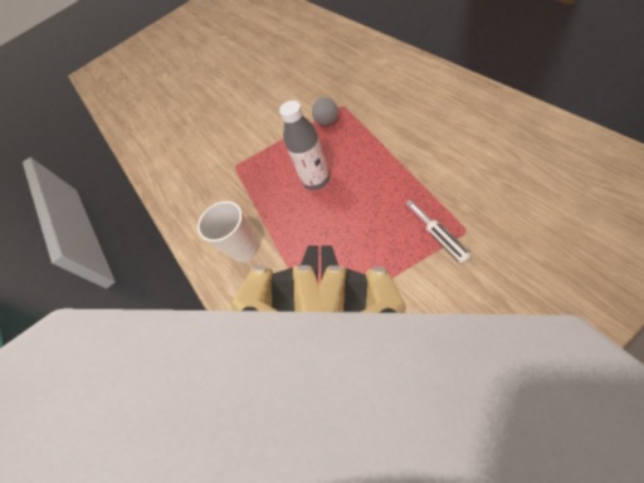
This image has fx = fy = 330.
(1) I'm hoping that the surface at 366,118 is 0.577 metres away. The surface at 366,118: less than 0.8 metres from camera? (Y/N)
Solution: Y.
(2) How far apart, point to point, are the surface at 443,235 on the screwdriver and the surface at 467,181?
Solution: Around 0.12 metres.
